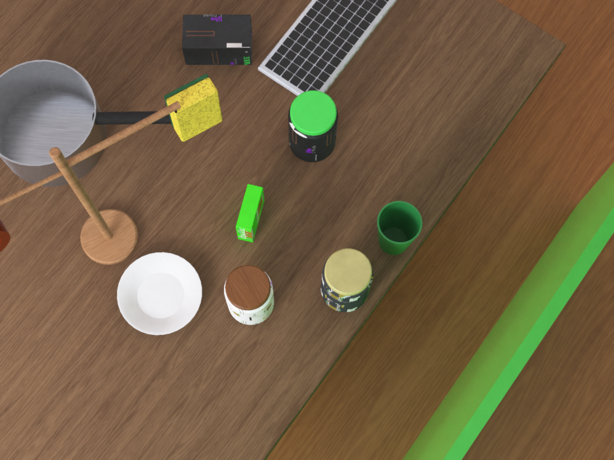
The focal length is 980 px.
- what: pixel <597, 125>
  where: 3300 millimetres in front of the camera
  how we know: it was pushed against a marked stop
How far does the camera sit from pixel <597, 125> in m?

In camera coordinates, pixel <597, 125> has a depth of 3.3 m.

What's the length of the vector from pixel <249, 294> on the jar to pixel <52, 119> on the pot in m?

In the real scene, pixel <249, 294> on the jar and pixel <52, 119> on the pot are separated by 0.7 m, point to point.

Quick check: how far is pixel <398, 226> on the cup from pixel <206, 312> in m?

The segment joining pixel <398, 226> on the cup and pixel <206, 312> has a length of 0.49 m.

